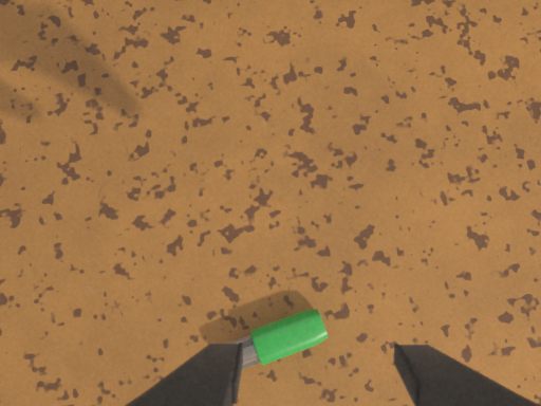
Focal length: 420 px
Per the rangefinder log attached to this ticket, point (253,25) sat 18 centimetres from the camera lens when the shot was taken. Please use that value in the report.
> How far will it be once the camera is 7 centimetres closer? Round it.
11 centimetres
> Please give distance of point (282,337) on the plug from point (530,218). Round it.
11 centimetres
